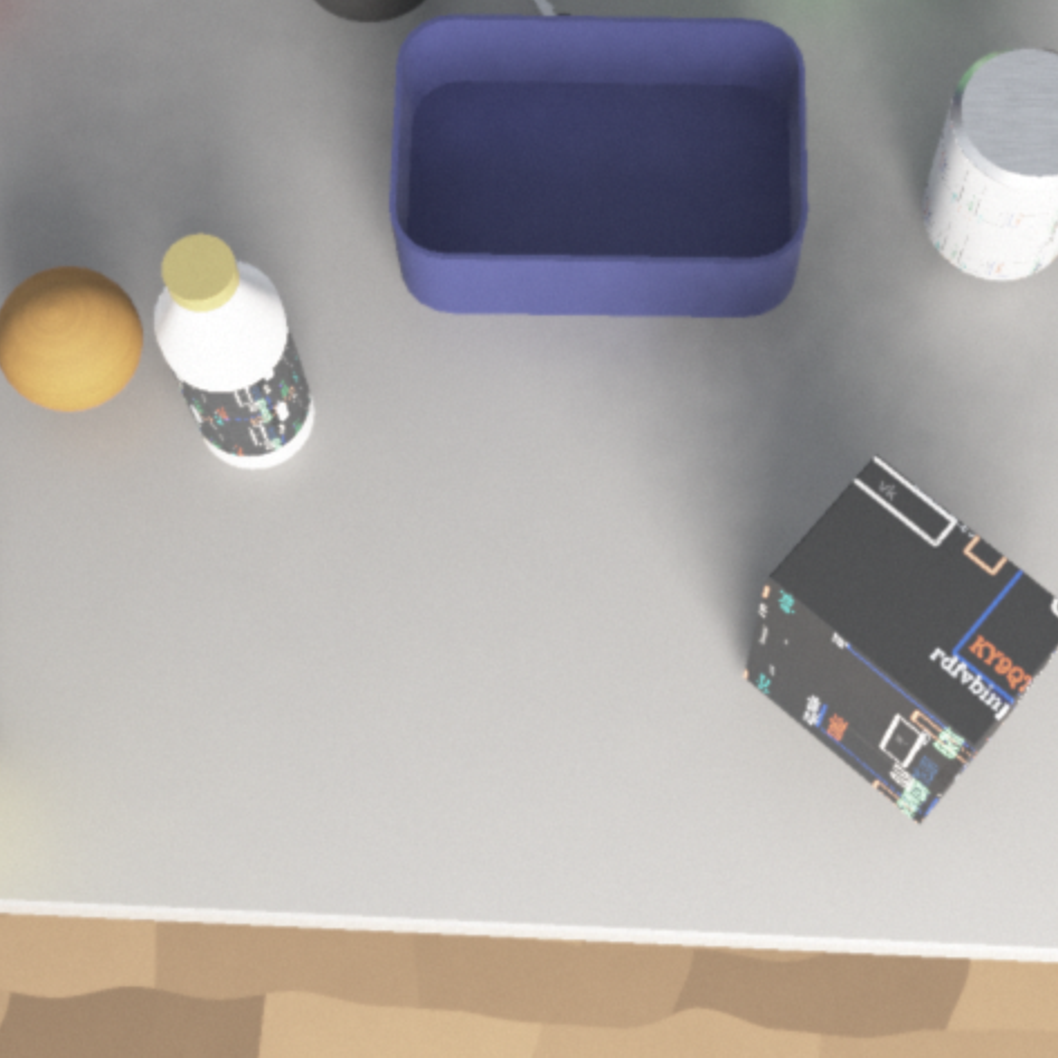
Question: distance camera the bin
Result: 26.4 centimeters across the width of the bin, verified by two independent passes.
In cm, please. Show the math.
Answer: Actual span = 26.4 cm (given)
Opposite edges: (392, 163), (806, 168)
Span in the image = √((806 − 392)² + (168 − 163)²) = 414 px
Focal length ≈ 2320 px
Depth = focal length × actual span / span in the image = 2320 × 26.4 / 414 = 147.9 cm
